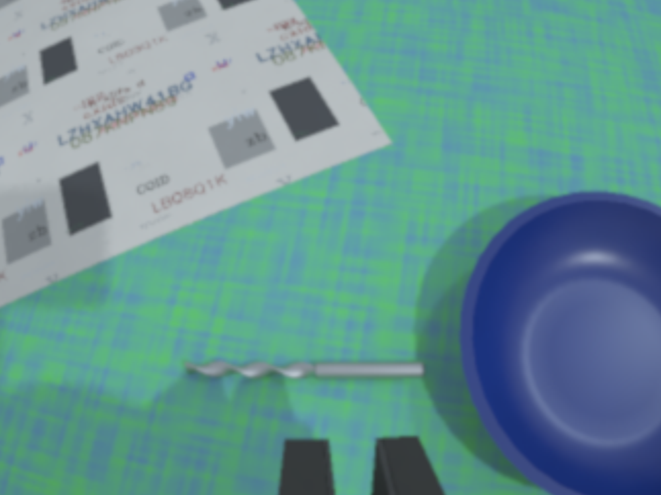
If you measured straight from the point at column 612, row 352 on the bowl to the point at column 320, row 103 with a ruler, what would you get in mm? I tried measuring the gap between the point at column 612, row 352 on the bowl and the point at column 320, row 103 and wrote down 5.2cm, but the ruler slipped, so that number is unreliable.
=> 121 mm
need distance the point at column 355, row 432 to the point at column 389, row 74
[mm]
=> 122 mm
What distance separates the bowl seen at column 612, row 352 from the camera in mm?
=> 143 mm
